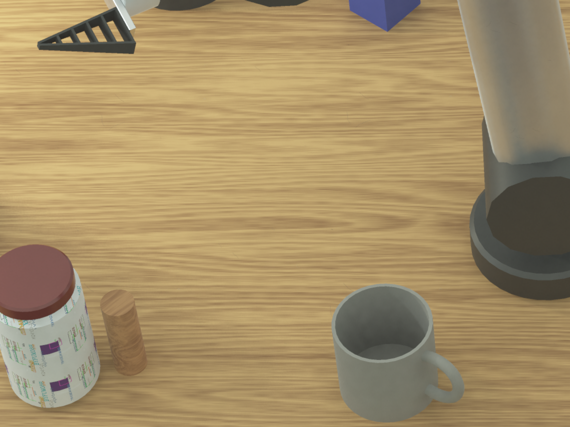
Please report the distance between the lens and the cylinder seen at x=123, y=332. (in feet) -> 7.5 feet
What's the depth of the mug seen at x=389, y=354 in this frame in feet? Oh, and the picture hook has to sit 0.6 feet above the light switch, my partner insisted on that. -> 7.5 feet
